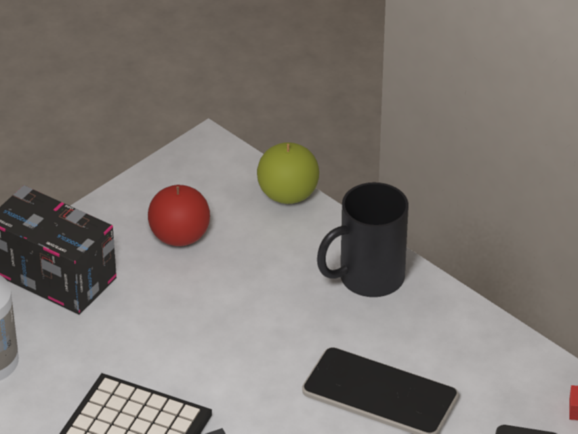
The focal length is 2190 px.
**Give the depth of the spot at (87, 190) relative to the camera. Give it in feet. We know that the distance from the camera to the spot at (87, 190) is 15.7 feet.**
15.7

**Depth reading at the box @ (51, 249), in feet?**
9.4

